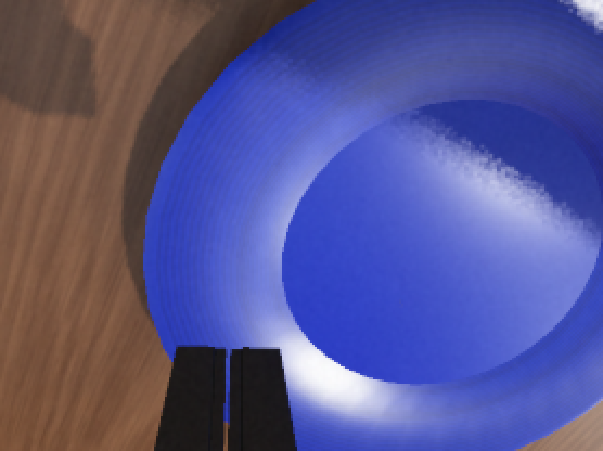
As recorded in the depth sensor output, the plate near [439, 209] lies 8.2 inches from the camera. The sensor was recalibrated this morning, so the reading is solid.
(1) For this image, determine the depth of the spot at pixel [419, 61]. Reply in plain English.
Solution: The spot at pixel [419, 61] is at a depth of 6.9 inches.
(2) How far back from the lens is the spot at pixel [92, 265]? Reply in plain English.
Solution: The spot at pixel [92, 265] sits 8.6 inches from the camera.
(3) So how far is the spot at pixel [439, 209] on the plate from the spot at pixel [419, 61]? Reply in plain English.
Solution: Going straight from the spot at pixel [439, 209] on the plate to the spot at pixel [419, 61] covers 2.2 inches.
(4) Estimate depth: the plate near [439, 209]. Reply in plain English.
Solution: The distance from the camera to the plate near [439, 209] is 8.2 inches.
